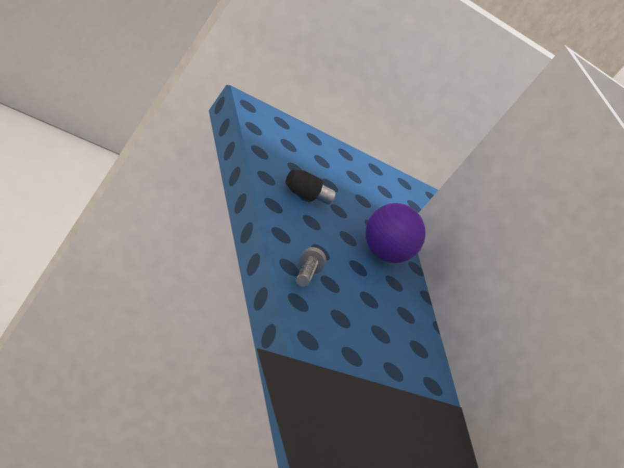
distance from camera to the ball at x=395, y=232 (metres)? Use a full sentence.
Along the camera's viewing axis, the ball at x=395, y=232 is 0.616 m out.

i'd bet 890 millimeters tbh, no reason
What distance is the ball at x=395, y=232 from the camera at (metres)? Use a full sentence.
The z-distance from the camera to the ball at x=395, y=232 is 0.616 m.

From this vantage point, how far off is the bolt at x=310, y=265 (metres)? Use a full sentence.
The z-distance from the camera to the bolt at x=310, y=265 is 0.552 m.

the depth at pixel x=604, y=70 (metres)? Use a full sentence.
Pixel x=604, y=70 has a depth from the camera of 5.468 m.

